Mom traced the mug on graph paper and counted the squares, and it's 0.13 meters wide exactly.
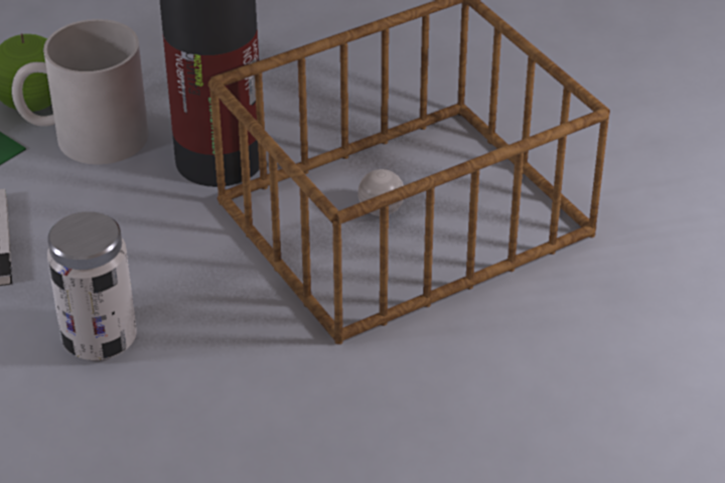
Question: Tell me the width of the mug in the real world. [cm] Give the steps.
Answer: True size = 13.0 cm, as given
No estimate is needed, so the answer is 13.0 cm.
